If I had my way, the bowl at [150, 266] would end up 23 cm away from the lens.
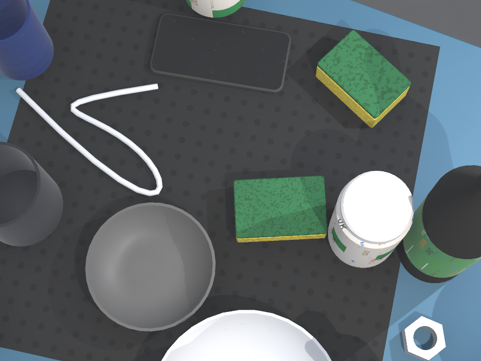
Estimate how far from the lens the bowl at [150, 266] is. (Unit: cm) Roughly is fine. About 91 cm
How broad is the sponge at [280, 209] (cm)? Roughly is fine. About 7 cm
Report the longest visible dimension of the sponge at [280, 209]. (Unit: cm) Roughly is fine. About 9 cm
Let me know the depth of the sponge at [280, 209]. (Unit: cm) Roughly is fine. About 90 cm
